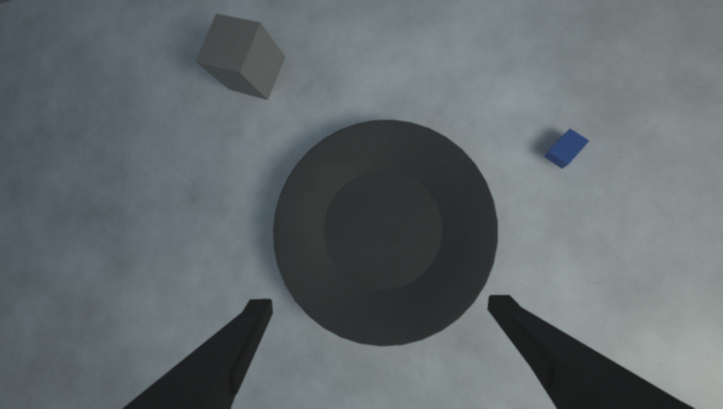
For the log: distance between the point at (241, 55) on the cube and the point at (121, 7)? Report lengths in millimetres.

Approximately 237 millimetres.

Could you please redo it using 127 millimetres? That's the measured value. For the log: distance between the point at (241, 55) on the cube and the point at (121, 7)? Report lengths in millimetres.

127 millimetres.

